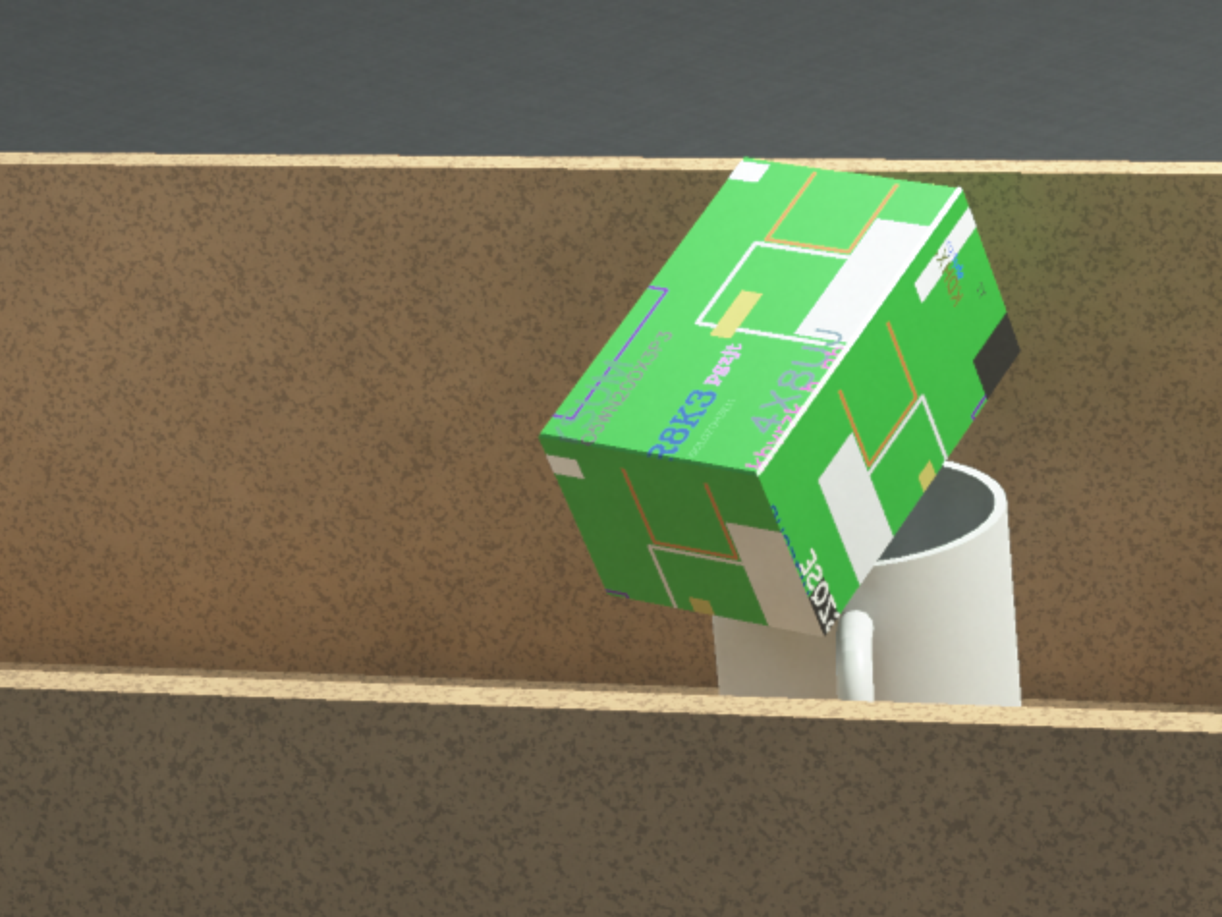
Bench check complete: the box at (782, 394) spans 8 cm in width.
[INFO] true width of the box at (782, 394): 8 cm
